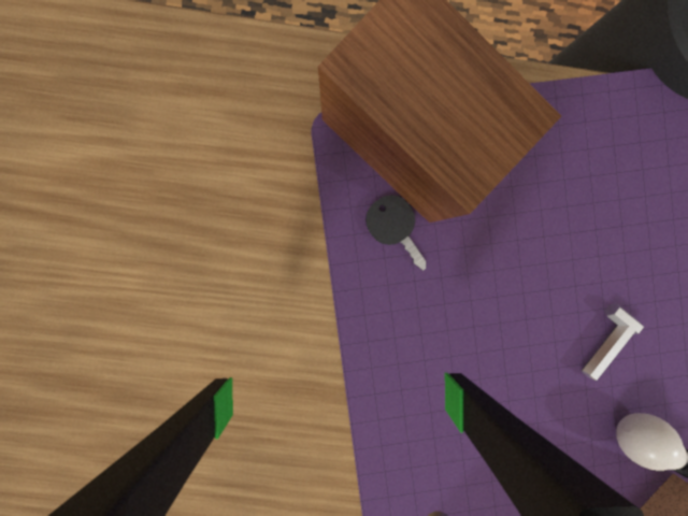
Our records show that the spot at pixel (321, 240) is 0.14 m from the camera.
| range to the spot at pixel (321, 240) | 0.14 m |
